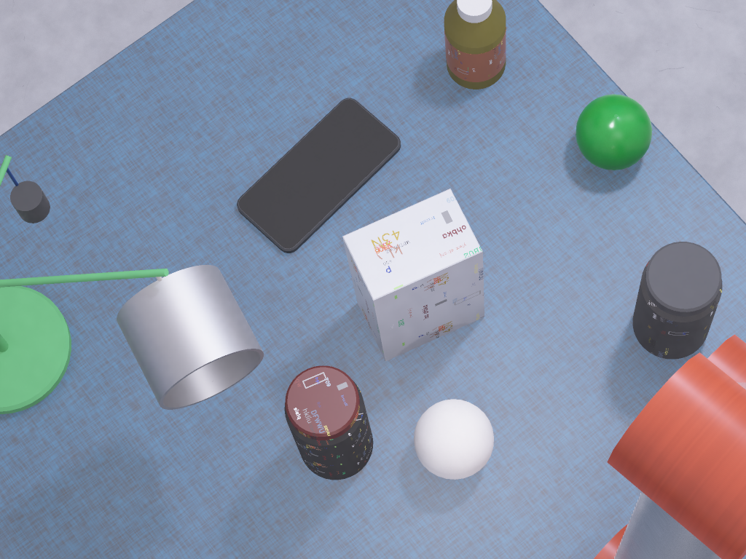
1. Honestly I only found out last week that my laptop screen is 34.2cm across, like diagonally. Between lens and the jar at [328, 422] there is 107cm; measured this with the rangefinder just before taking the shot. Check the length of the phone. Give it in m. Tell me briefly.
0.11 m.
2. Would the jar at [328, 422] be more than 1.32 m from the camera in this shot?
no
